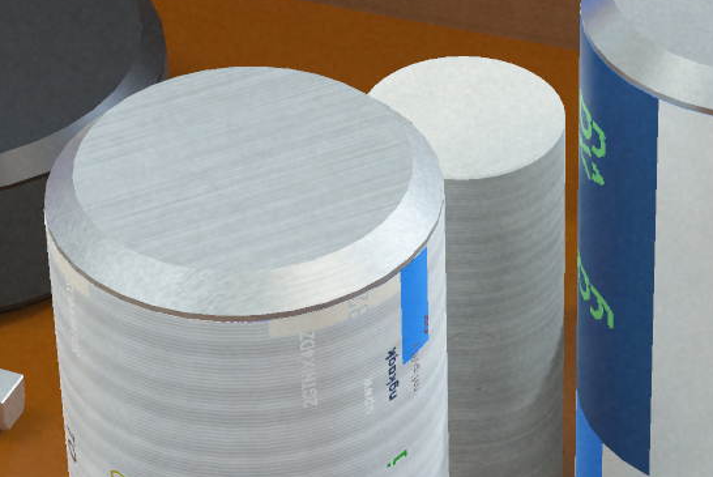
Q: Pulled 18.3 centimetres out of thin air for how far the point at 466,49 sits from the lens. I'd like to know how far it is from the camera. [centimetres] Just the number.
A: 78.8
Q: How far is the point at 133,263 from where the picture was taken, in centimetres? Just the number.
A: 52.3
